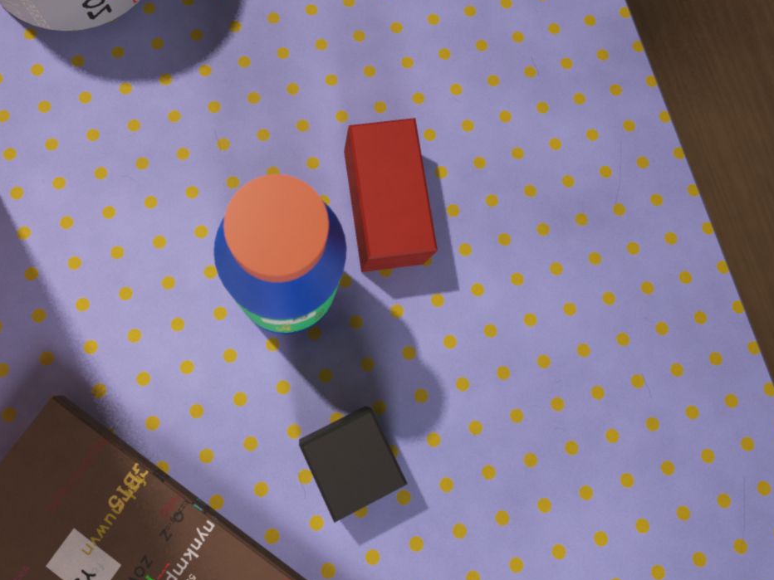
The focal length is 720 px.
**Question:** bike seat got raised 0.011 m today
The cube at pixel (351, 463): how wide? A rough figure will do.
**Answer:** about 0.03 m

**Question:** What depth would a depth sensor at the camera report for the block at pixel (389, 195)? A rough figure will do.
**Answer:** about 0.31 m

